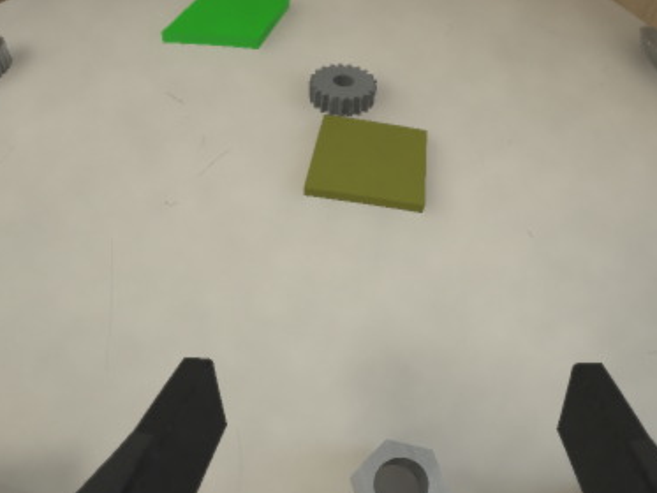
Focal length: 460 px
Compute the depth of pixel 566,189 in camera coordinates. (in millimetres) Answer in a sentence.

The camera is 220 millimetres from pixel 566,189.

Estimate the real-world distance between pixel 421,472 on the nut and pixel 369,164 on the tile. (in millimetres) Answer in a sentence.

They're about 136 millimetres apart.

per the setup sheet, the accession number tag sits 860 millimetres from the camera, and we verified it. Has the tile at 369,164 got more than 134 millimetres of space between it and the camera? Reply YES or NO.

YES

